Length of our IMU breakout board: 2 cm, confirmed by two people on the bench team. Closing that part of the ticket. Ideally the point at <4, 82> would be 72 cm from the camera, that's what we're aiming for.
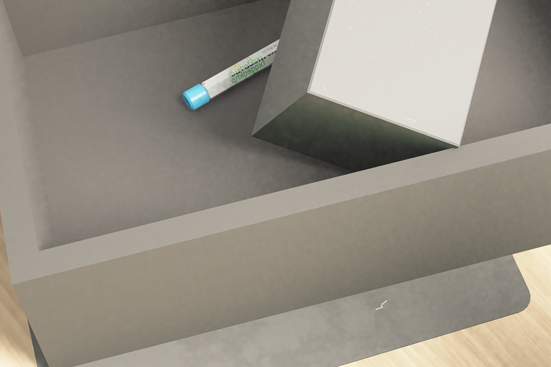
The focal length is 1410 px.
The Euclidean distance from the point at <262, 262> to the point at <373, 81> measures 9 cm.
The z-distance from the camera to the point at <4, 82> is 63 cm.
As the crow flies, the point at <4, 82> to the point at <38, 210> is 6 cm.
